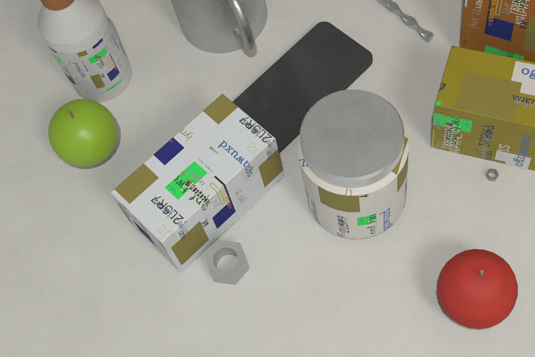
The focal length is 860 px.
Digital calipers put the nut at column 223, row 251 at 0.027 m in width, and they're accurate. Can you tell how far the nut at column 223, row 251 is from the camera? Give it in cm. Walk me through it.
Actual size ≈ 2.7 cm (from the question)
Opposite edges: (208, 269), (244, 255)
Apparent size = √((244 - 208)² + (269 - 255)²) = 39 px
Distance = focal length × actual size / apparent size = 860 × 2.7 / 39 = 59.5 cm
